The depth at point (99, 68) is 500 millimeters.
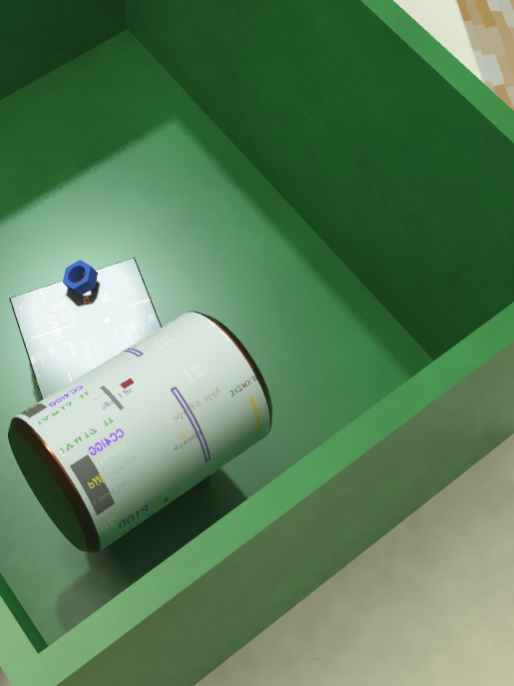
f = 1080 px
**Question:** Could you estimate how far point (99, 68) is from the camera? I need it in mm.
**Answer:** 500 millimeters

